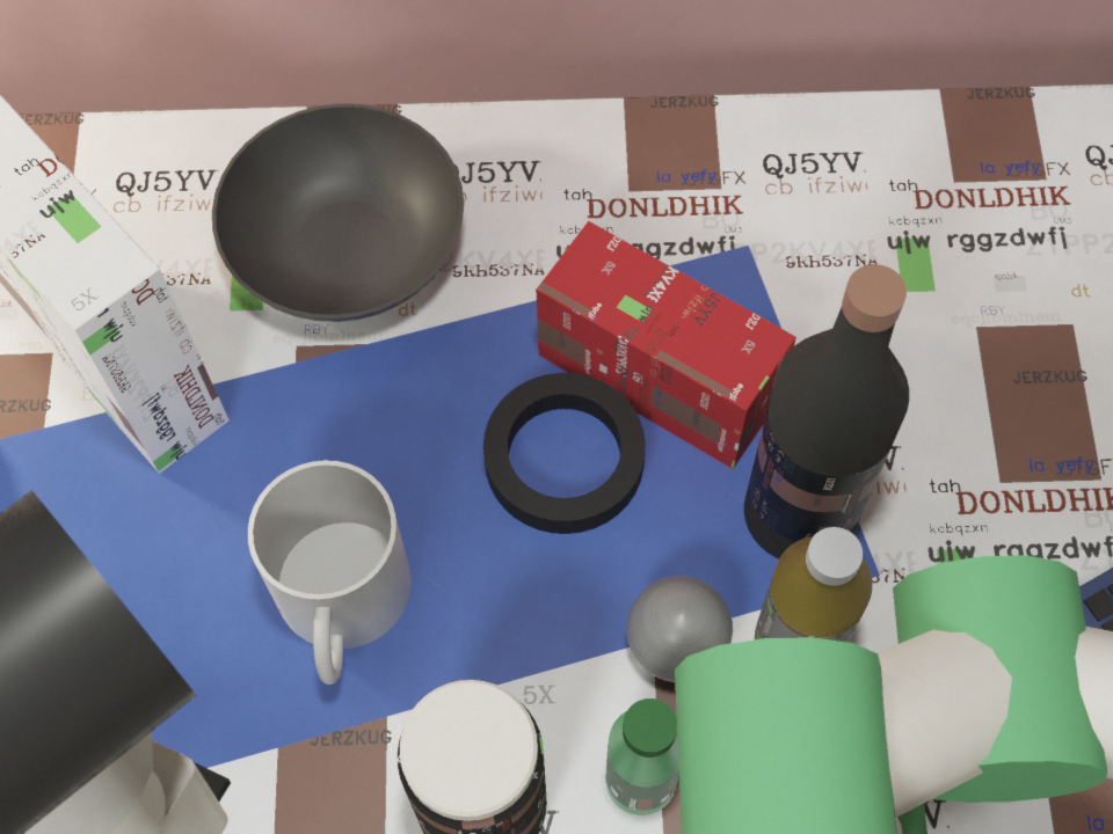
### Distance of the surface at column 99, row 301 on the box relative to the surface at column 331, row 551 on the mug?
24.4cm

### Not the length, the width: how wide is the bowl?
17.5cm

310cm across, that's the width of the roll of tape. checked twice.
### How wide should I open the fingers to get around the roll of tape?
Roughly 10.6cm. The 310cm figure must have the wrong number or unit.

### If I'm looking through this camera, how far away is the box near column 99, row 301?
92.4cm

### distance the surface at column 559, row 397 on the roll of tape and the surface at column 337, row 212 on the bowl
22.6cm

